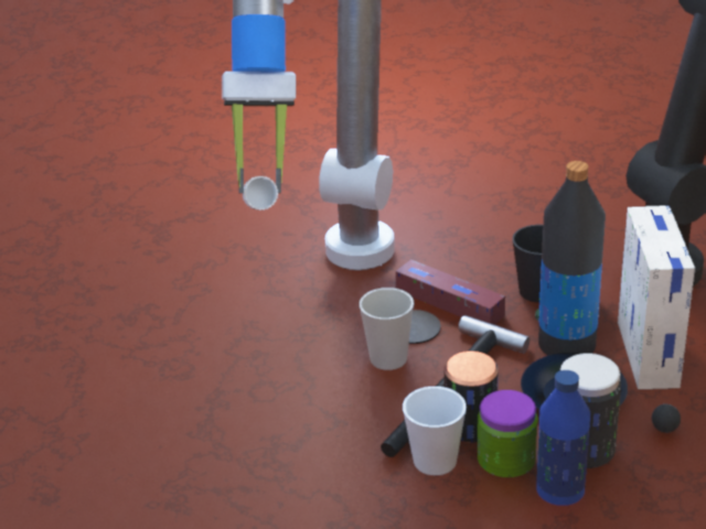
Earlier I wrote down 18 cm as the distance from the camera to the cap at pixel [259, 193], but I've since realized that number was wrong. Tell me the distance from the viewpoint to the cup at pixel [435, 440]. 164 cm
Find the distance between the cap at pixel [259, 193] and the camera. 172 cm
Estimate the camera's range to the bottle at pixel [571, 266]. 178 cm
